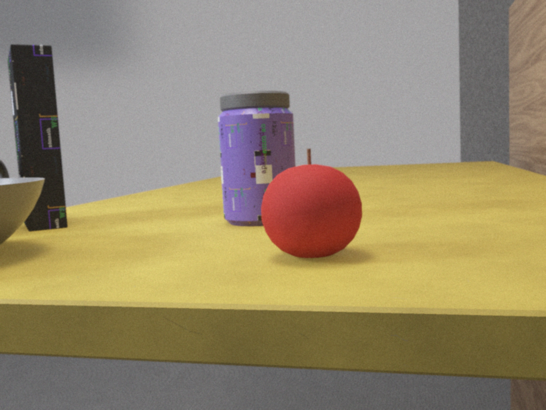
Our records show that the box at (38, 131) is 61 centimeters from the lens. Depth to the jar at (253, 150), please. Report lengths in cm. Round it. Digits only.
55
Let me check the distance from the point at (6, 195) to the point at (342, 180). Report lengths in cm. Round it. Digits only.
25
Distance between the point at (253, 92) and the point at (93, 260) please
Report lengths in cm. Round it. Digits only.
23
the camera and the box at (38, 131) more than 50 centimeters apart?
yes
